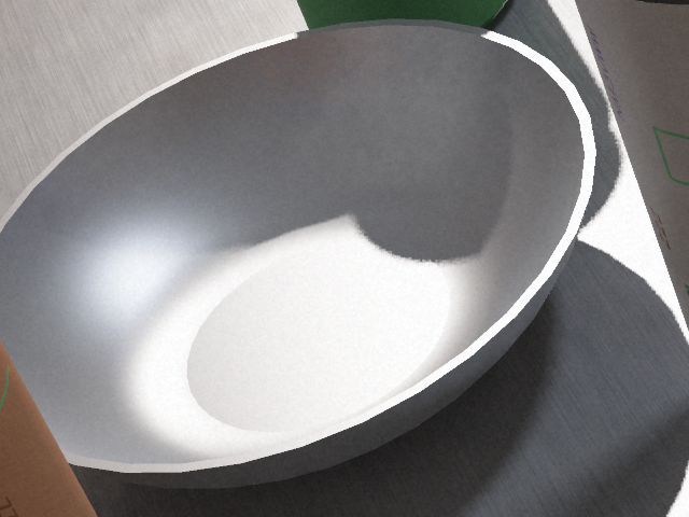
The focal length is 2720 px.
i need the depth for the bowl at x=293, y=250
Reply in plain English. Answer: Approximately 78.9 centimetres.
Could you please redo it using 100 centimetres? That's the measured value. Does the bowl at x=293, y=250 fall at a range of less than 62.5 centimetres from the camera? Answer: no
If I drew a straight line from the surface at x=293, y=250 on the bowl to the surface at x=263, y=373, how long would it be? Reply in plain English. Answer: 6.5 centimetres
